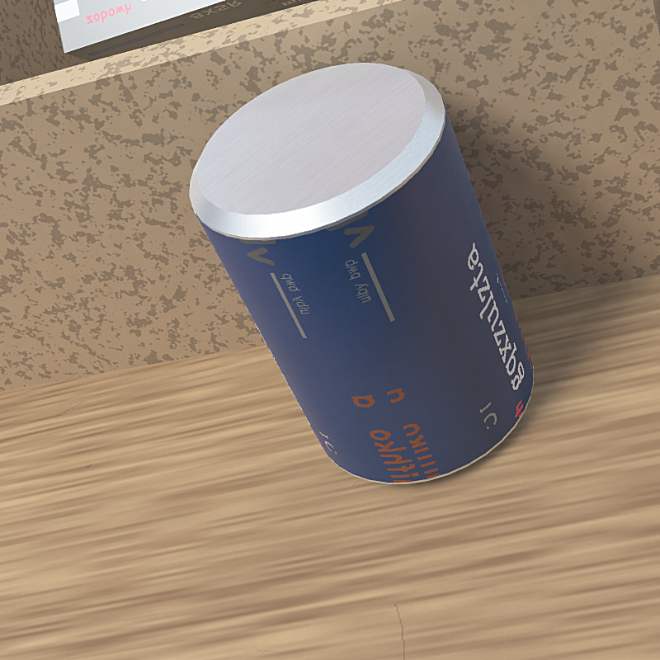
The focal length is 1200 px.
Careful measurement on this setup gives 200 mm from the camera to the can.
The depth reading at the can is 200 mm.
